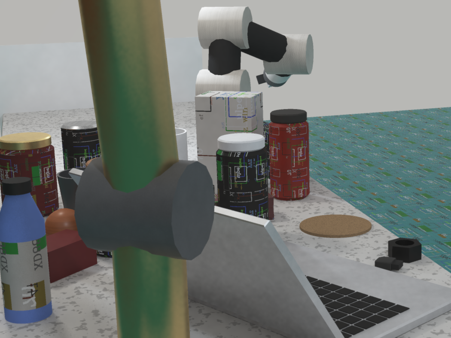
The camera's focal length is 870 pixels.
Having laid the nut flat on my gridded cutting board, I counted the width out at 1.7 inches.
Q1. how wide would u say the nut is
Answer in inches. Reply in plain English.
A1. 1.7 inches wide.

